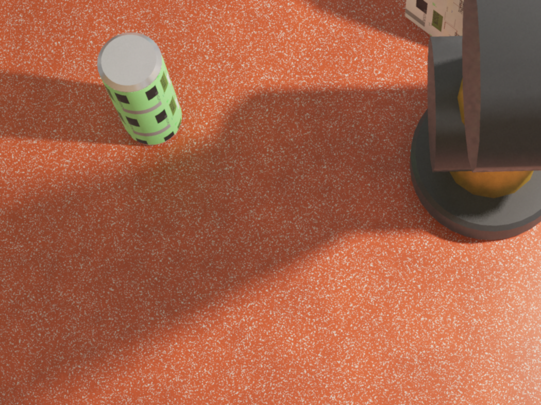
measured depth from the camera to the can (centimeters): 109
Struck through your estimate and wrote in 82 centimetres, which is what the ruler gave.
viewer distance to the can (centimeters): 82
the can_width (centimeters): 4
